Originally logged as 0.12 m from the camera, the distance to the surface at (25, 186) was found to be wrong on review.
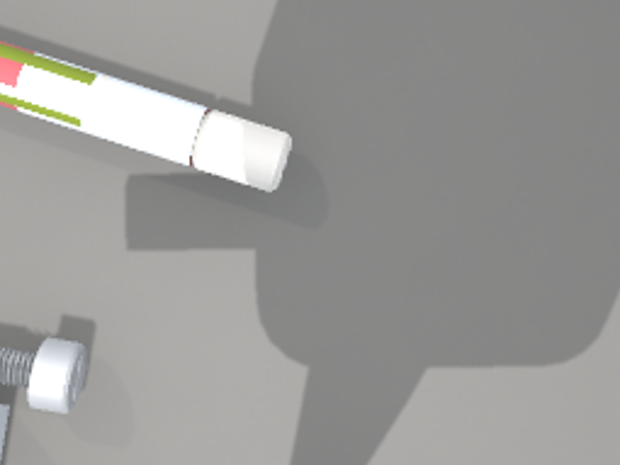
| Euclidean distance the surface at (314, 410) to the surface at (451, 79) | 0.06 m |
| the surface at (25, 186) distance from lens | 0.135 m |
